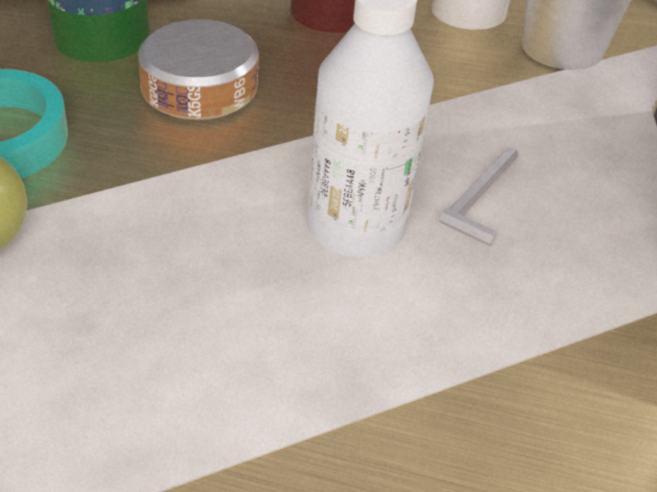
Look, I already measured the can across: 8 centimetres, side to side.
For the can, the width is 8 centimetres.
